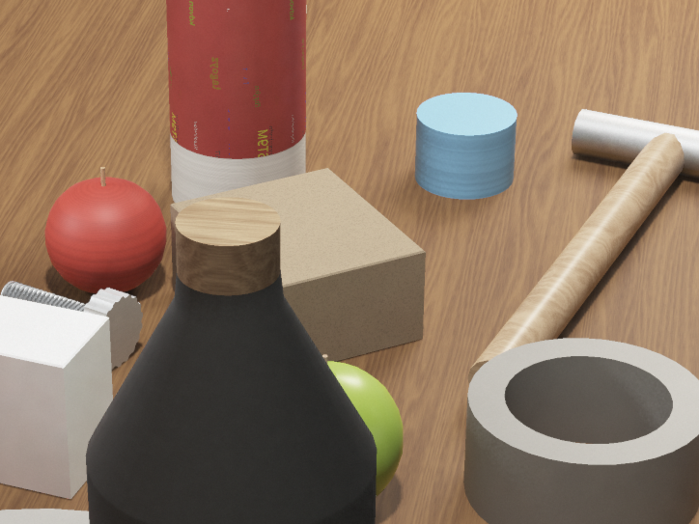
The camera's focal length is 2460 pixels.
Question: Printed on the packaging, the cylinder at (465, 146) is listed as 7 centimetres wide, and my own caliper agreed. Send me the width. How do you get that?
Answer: Actual size = 7.0 cm (as stated)
There's nothing to calculate: the width is 7.0 cm.
